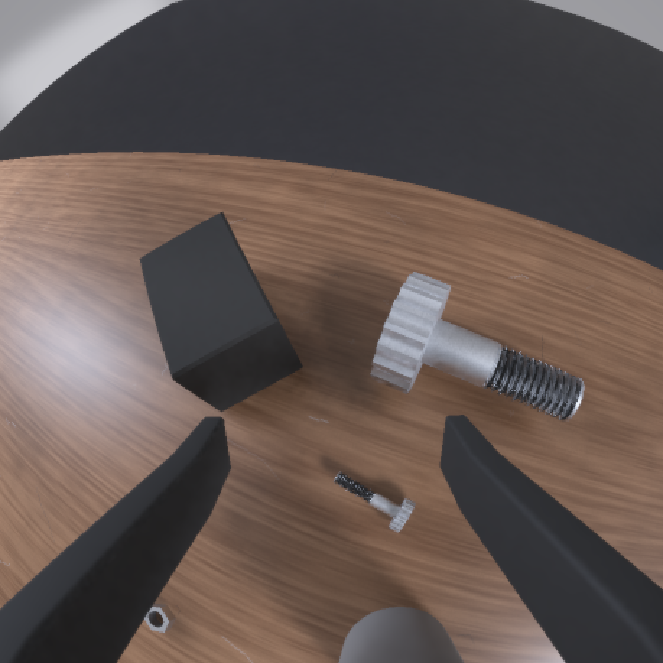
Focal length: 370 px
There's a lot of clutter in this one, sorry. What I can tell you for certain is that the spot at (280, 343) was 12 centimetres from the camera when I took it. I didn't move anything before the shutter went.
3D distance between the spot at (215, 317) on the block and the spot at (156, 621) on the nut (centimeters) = 12
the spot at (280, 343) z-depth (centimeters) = 12
